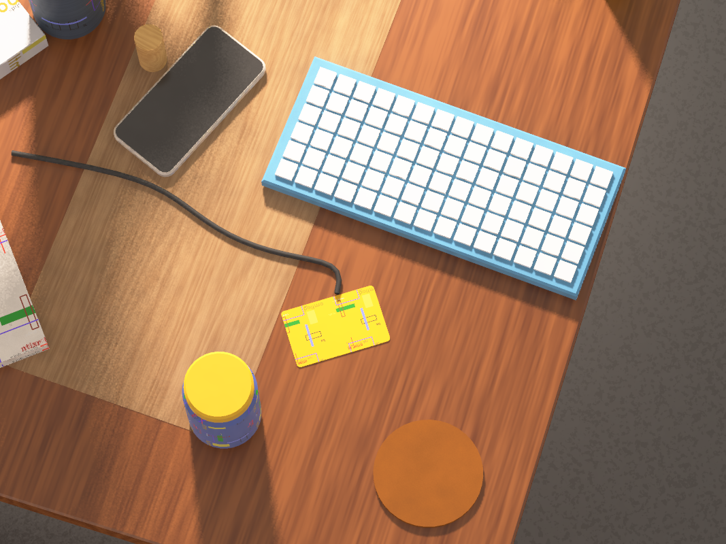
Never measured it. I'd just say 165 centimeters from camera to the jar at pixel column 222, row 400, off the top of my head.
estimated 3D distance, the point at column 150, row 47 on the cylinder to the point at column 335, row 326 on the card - 30 centimeters
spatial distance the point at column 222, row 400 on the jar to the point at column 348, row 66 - 37 centimeters
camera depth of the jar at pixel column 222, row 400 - 225 centimeters
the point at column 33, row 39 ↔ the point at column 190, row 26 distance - 15 centimeters
